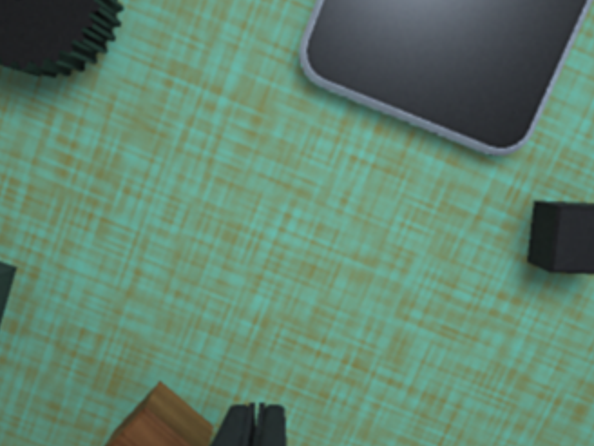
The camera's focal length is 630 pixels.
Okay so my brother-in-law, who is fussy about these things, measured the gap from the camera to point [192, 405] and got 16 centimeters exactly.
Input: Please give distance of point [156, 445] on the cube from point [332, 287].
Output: Straight line: 6 centimeters.
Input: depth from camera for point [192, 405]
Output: 16 centimeters from the camera.
